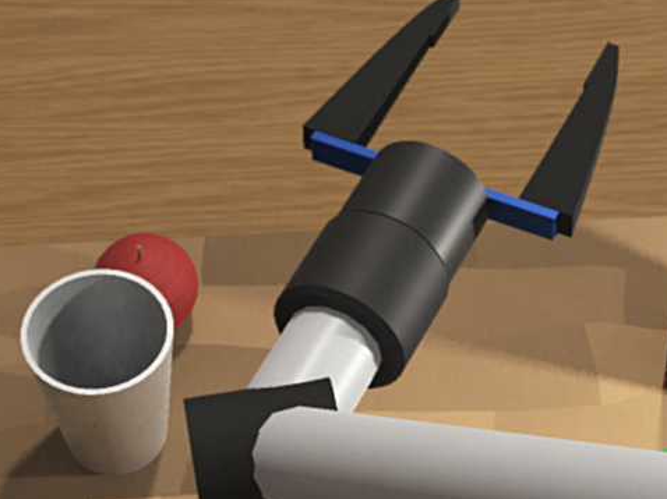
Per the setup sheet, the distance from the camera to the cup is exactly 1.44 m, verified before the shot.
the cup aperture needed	0.08 m.
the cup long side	0.12 m.
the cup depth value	1.44 m.
